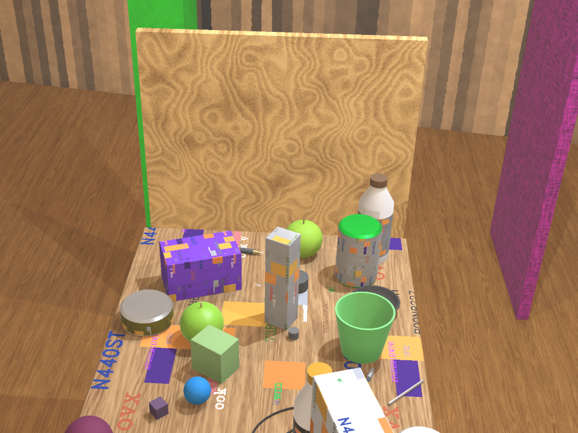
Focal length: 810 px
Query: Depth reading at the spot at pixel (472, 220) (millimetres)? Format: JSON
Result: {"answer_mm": 3273}
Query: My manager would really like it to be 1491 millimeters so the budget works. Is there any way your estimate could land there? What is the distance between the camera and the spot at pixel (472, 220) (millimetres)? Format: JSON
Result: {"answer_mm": 3273}
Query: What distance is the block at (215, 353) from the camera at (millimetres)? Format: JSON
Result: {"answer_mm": 1175}
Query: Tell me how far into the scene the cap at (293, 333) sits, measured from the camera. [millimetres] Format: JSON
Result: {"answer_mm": 1282}
